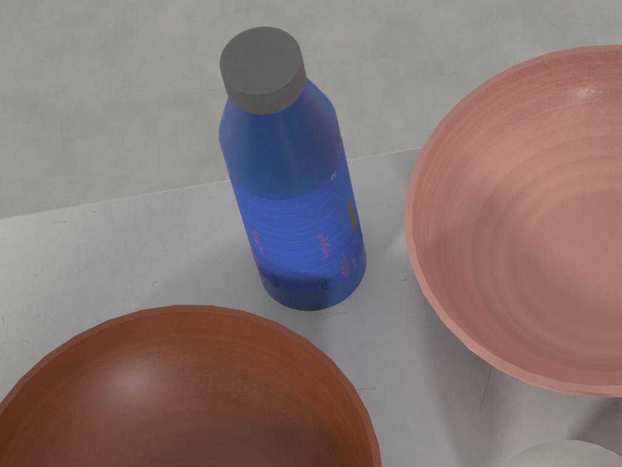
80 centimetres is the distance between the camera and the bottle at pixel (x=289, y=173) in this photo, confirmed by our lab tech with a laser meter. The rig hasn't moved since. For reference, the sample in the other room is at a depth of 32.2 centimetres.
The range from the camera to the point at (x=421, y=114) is 182.2 centimetres.
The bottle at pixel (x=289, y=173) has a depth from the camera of 80 centimetres.
